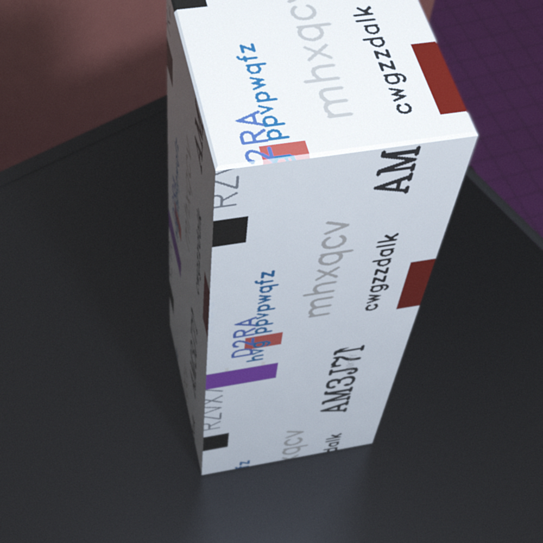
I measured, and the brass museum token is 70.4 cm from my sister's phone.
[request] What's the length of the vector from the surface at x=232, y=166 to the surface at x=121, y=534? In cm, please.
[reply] About 19.5 cm
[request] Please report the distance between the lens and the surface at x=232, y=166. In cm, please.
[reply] About 27.4 cm
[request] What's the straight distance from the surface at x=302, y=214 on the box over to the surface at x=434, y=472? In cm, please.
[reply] About 18 cm
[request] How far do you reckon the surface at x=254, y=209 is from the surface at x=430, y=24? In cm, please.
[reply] About 208.5 cm
